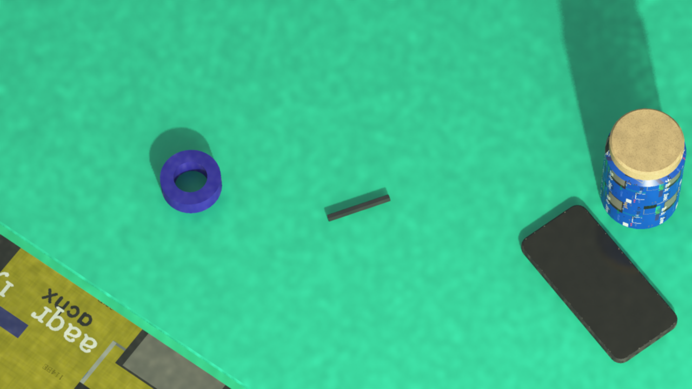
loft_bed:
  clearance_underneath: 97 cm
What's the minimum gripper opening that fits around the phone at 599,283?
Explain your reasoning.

Depth ≈ 294.7 cm
Endpoints: (569, 308), (628, 259)
Span in pixels = √((628 − 569)² + (308 − 259)²) = 77 px
Focal length ≈ 3180 px
True span = depth × span in pixels ÷ focal length = 294.7 × 77 ÷ 3180 = 7.1 cm
